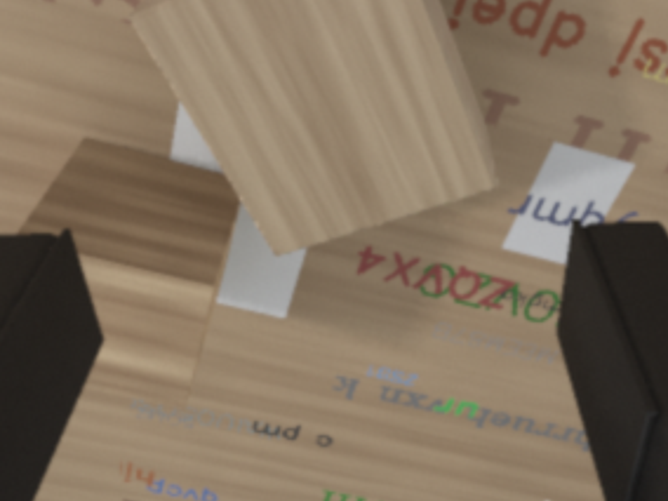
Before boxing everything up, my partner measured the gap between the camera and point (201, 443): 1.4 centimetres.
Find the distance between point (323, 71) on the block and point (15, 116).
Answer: Approx. 9.7 centimetres
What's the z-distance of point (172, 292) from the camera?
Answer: Approx. 17.9 centimetres
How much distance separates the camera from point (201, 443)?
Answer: It looks closer to 28.9 centimetres, so I'd double-check that 1.4 centimetres.
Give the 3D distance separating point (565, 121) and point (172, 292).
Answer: Approx. 11 centimetres
